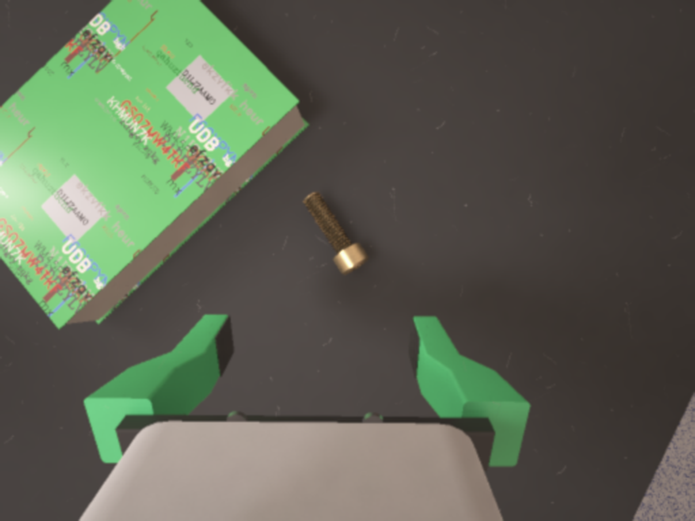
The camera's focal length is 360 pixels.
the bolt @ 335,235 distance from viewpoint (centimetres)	21.3
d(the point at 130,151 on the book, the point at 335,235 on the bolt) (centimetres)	12.7
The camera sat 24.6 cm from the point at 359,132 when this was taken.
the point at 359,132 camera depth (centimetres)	24.6
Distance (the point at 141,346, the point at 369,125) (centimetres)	21.5
